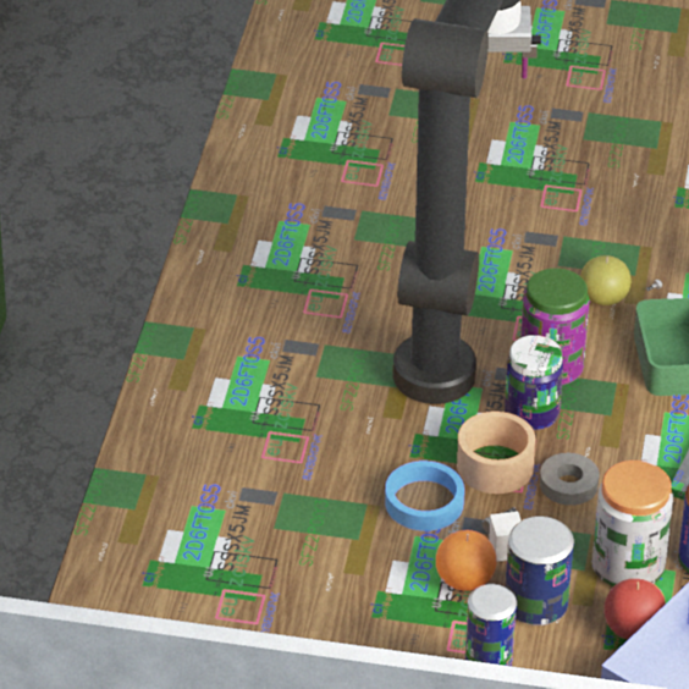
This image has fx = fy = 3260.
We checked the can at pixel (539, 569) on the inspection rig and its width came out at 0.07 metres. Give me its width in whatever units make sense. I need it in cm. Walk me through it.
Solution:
True span ≈ 7.0 cm (as stated)
So the width is 7.0 cm.
